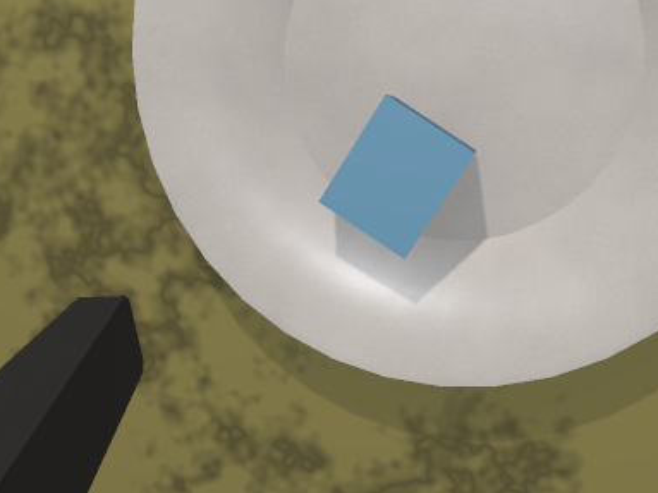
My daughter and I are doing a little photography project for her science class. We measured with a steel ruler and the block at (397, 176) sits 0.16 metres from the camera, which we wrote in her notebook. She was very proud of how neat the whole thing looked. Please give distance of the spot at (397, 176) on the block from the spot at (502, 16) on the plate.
0.05 metres
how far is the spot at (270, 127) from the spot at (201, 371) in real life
0.077 metres
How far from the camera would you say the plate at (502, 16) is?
0.165 metres
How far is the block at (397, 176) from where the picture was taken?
0.16 metres
